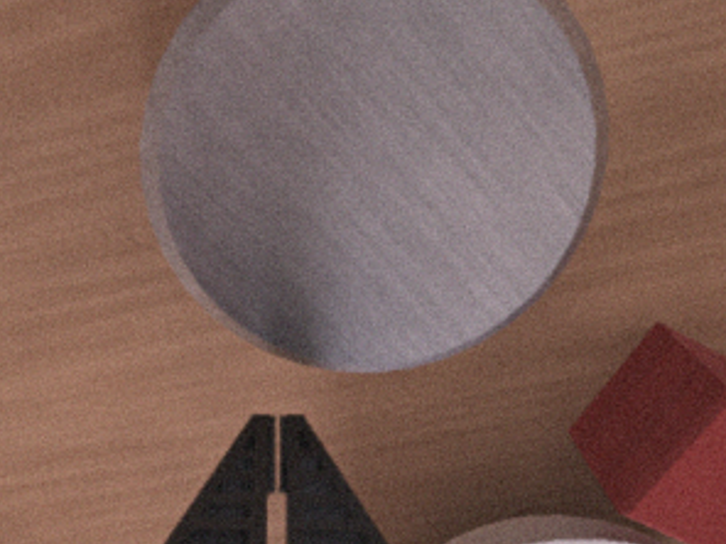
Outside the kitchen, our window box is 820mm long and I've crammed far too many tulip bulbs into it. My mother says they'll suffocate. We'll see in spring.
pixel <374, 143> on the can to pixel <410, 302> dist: 32mm
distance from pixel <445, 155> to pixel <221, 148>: 39mm
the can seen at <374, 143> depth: 123mm
